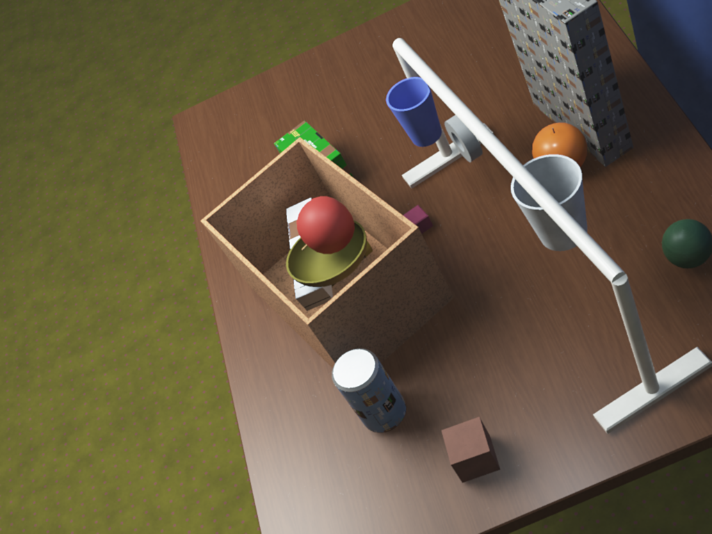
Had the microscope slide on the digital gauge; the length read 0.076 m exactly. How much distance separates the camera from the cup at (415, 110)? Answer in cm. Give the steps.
True size ≈ 10.3 cm
Edges: (399, 82), (437, 140)
Size in the image = √((437 − 399)² + (140 − 82)²) = 69 px
Focal length ≈ 1070 px
Depth = focal length × true size / size in the image = 1070 × 10.3 / 69 = 159.7 cm
